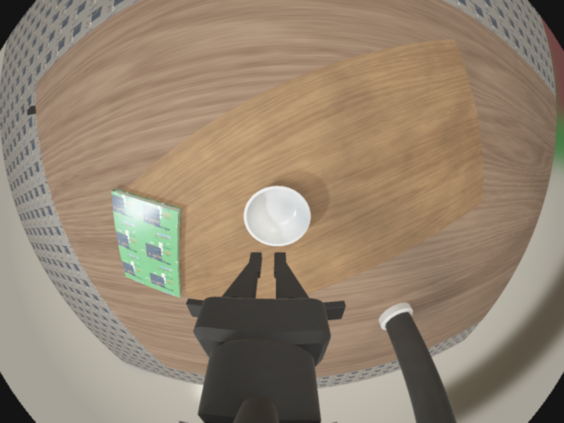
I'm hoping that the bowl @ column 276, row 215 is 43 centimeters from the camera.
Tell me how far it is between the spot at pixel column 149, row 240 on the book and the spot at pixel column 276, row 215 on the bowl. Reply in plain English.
Just about 22.2 centimeters.

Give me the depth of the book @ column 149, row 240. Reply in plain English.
Roughly 28.7 centimeters from the viewpoint.

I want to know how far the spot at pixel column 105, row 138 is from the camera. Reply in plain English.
Close to 22.3 centimeters.

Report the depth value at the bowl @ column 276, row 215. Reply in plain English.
Its depth is about 28 centimeters.

